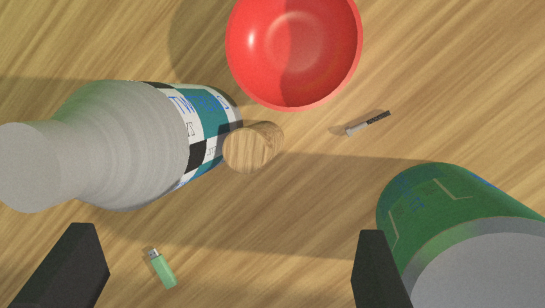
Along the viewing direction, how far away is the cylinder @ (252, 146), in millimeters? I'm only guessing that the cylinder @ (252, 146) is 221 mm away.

around 190 mm

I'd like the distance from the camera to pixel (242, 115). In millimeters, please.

around 246 mm

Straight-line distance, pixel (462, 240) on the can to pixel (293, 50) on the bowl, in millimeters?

around 153 mm

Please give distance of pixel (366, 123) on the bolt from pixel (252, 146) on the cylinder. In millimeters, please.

around 81 mm

